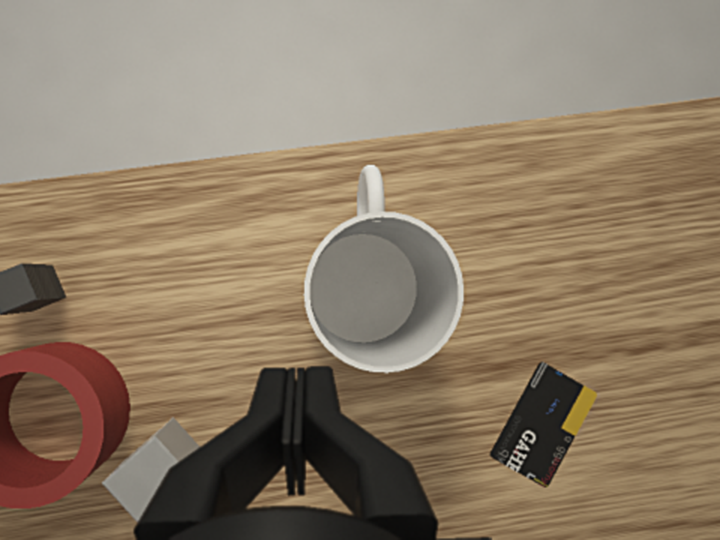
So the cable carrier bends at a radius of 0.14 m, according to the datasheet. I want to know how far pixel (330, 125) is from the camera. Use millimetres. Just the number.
1220
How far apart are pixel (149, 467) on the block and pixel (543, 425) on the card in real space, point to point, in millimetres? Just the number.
296
